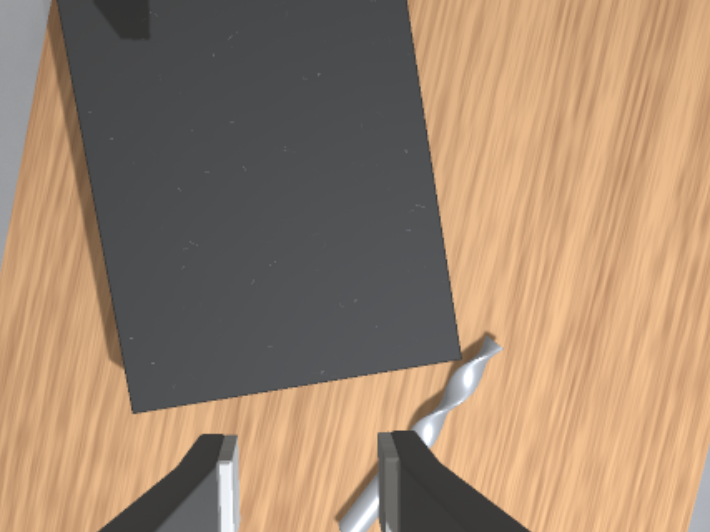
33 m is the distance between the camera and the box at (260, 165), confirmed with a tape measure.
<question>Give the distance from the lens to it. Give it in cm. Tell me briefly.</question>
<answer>33 m can't be right. It looks like about 33 centimeters.</answer>
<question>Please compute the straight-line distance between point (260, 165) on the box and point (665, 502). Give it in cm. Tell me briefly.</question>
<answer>25 centimeters</answer>
